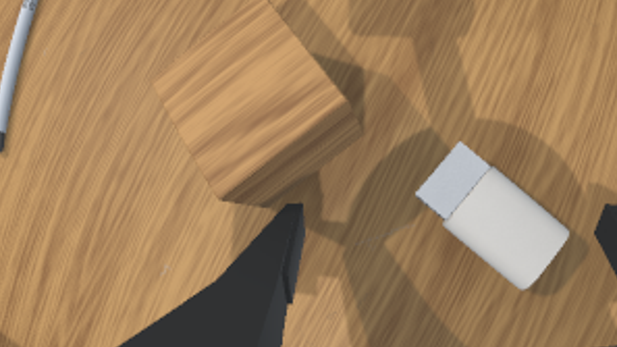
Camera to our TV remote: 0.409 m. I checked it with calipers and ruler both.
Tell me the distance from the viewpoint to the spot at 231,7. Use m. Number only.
0.169
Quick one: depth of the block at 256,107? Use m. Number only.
0.114
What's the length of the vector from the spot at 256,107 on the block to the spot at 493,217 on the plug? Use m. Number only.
0.076
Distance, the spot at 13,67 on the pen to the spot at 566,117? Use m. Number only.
0.254
